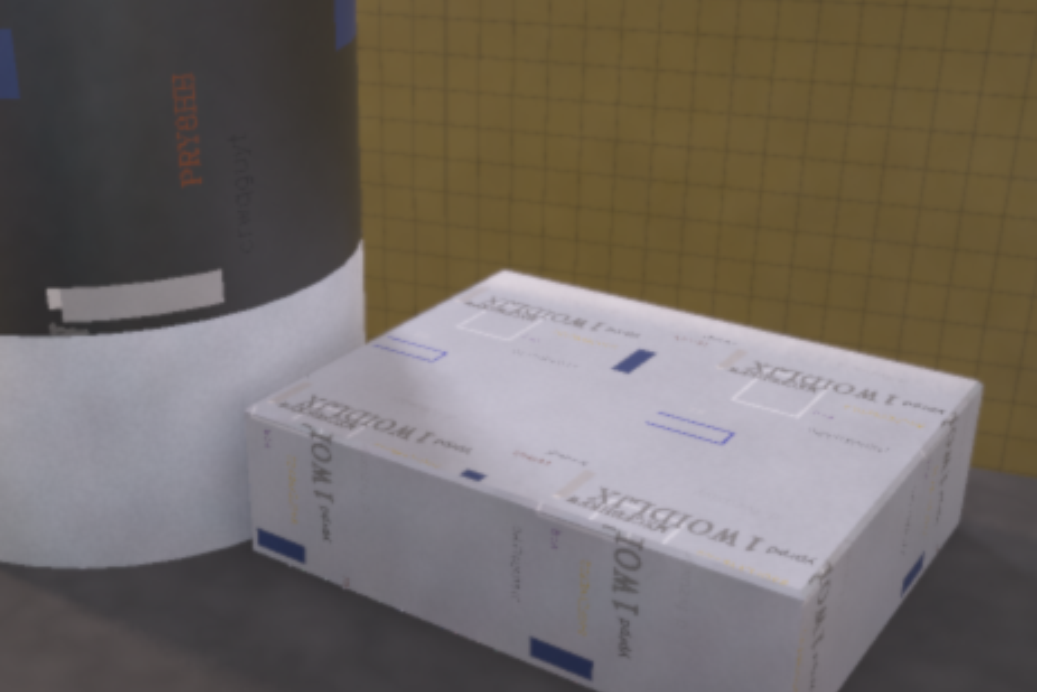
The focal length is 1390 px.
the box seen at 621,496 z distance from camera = 0.186 metres
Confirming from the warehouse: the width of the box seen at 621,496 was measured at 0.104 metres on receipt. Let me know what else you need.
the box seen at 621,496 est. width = 0.104 metres
